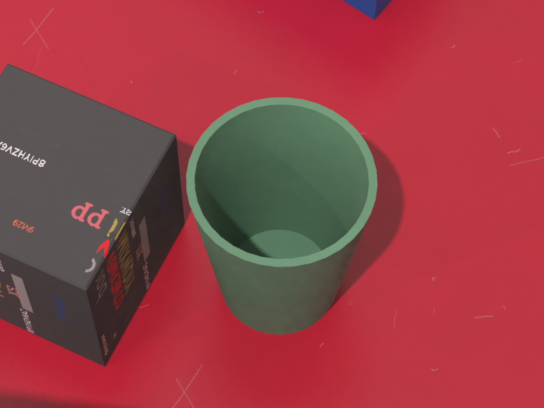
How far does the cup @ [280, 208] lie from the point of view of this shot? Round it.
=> roughly 62 cm
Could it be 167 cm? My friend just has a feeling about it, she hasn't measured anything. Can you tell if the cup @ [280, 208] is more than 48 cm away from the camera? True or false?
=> true
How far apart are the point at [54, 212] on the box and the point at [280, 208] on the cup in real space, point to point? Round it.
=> roughly 10 cm
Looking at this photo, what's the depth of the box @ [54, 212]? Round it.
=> roughly 56 cm
